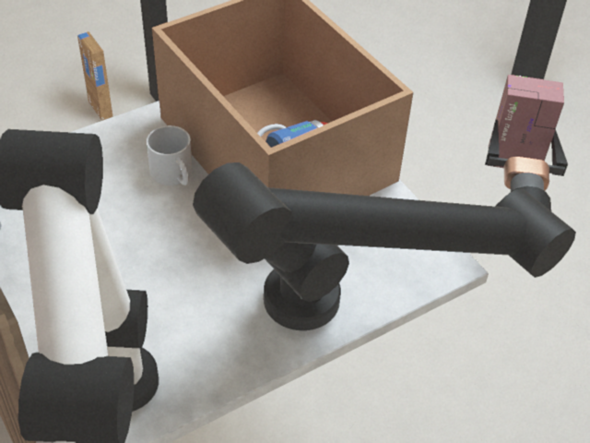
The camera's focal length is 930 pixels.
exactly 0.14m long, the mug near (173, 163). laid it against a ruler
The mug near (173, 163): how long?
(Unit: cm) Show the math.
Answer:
True size = 14.0 cm (your figure)
There's nothing to calculate: the length is 14.0 cm.
